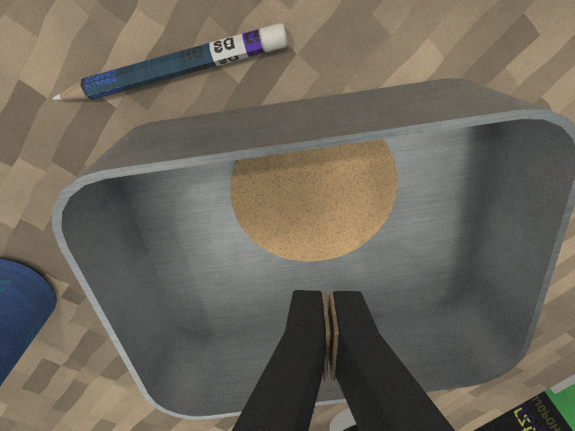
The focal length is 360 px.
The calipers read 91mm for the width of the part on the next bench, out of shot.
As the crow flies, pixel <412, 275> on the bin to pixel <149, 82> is 185mm.
